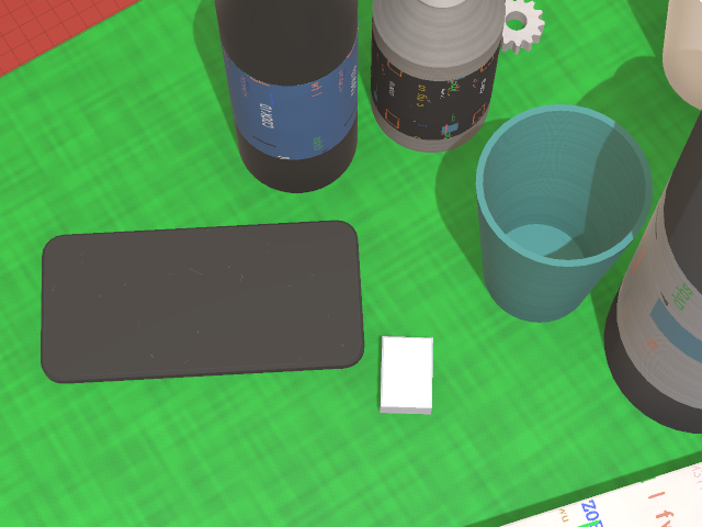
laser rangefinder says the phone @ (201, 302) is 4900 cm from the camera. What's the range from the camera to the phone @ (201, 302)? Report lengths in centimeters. I think there's been a mix-up: it looks like 74.6 cm, not 4900 cm.
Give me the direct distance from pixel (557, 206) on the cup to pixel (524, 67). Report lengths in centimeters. 9 cm.
